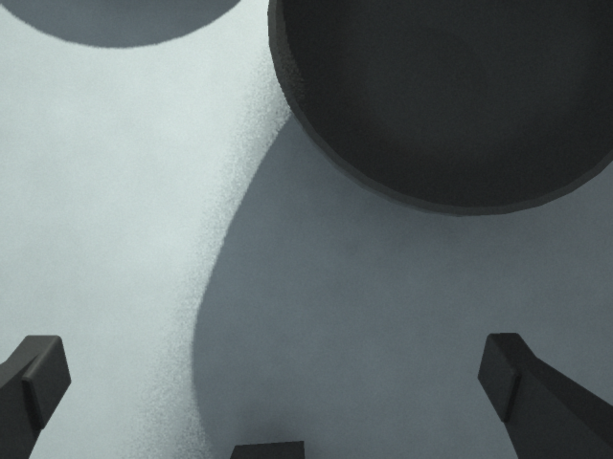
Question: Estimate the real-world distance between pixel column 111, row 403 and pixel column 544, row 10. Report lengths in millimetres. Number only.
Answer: 268

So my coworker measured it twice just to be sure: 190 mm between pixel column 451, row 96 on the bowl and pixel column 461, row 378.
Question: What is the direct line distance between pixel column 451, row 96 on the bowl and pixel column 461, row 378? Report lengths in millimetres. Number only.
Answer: 190

